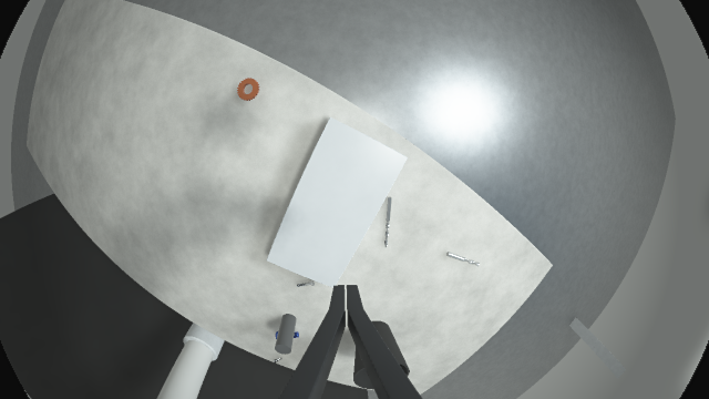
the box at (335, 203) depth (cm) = 30
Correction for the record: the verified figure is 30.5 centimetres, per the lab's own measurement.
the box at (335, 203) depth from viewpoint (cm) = 30.5
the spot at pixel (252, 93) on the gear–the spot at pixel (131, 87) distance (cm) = 25.7
